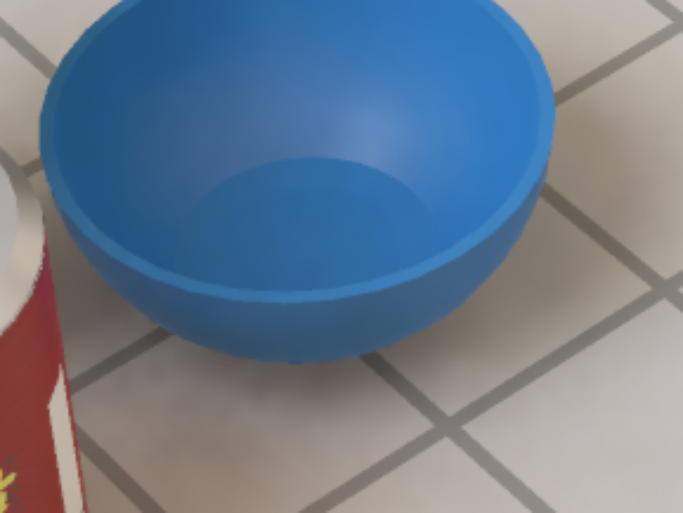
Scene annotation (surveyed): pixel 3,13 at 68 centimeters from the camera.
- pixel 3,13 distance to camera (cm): 68
